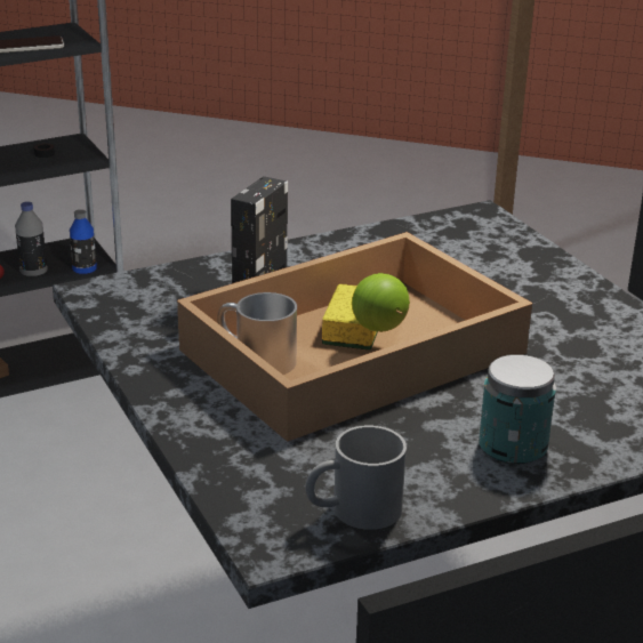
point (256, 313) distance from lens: 5.5 ft
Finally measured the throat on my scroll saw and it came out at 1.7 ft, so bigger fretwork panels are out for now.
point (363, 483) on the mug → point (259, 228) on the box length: 1.6 ft
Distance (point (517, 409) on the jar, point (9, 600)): 4.9 ft
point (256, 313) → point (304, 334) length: 0.3 ft
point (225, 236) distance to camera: 13.5 ft
